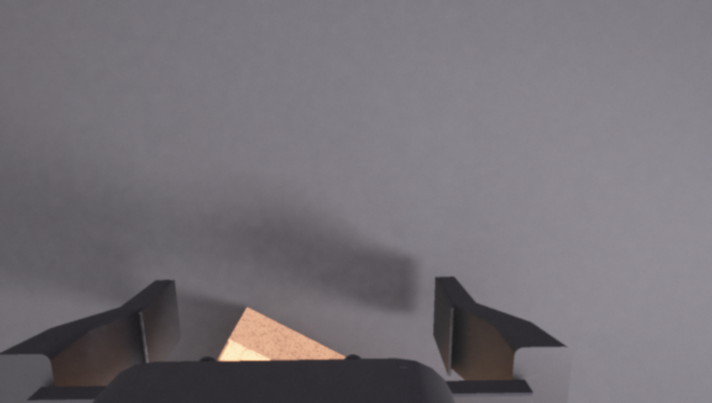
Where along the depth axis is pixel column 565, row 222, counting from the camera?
About 0.16 m.
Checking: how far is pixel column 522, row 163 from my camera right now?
About 0.15 m.
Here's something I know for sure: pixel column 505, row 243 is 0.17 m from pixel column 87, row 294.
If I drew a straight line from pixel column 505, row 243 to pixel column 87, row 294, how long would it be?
0.17 m.
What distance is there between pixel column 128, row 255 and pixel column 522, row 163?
About 0.16 m.
